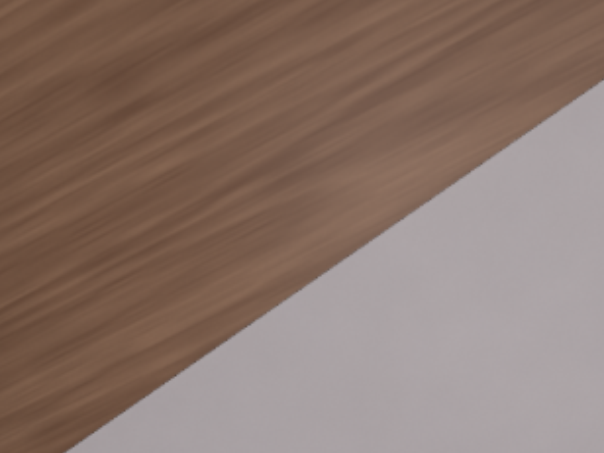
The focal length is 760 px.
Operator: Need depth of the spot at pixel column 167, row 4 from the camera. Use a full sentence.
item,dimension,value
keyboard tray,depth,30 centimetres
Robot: The depth at the spot at pixel column 167, row 4 is 16.3 centimetres.
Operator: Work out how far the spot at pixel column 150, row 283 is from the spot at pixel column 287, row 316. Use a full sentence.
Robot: Between the spot at pixel column 150, row 283 and the spot at pixel column 287, row 316, the distance is 3.3 centimetres.
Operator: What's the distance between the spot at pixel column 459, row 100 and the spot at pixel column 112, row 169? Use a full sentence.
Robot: Measured in 3D, the distance from the spot at pixel column 459, row 100 to the spot at pixel column 112, row 169 is 7.8 centimetres.
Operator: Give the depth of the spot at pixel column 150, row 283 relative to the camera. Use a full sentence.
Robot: The depth of the spot at pixel column 150, row 283 is 17.6 centimetres.
